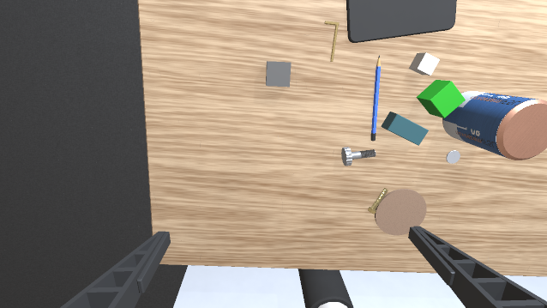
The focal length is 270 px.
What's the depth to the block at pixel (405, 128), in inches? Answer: I'd estimate 16in.
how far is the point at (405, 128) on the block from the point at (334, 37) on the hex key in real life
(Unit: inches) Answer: Close to 7in.
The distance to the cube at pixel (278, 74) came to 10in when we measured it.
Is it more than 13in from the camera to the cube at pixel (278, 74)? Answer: No
